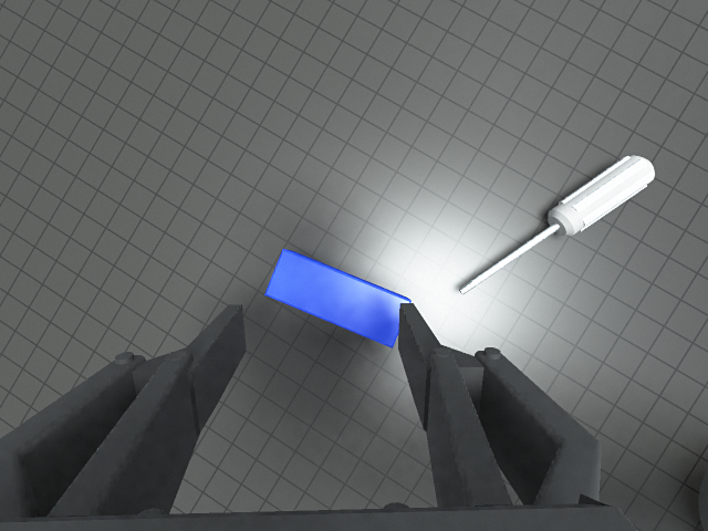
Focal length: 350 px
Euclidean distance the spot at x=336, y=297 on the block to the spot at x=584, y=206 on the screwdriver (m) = 0.162
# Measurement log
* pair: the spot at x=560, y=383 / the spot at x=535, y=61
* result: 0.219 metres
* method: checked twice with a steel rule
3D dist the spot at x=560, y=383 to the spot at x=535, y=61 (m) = 0.219
